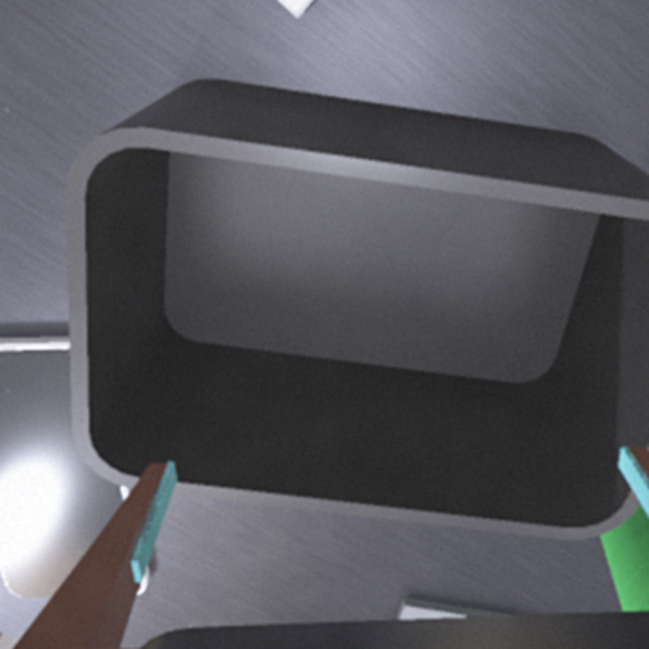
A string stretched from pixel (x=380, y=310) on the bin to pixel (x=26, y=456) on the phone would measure 180mm.
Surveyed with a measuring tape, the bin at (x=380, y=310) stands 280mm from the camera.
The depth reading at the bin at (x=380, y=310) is 280mm.
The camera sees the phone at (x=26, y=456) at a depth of 318mm.
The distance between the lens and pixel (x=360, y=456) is 238mm.
